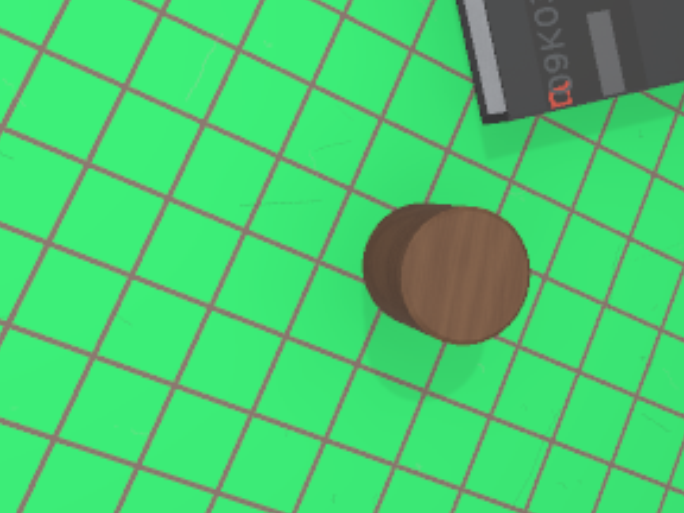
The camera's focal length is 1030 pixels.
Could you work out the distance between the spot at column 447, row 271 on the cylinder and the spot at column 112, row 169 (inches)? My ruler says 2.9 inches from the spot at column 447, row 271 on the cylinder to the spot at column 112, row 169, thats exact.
2.9 inches.
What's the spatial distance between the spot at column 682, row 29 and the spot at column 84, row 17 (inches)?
5.3 inches.
